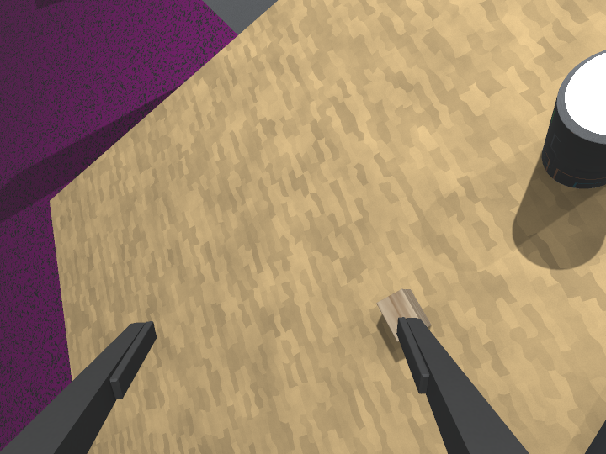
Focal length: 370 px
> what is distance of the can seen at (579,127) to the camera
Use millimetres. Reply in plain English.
238 mm.
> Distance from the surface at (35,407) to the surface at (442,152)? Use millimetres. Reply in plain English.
Somewhere around 2166 mm.
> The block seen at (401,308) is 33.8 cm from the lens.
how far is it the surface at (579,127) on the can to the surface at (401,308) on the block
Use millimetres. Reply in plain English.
194 mm
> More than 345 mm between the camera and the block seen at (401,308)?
No
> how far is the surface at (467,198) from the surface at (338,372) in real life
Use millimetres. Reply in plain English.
I get 226 mm.
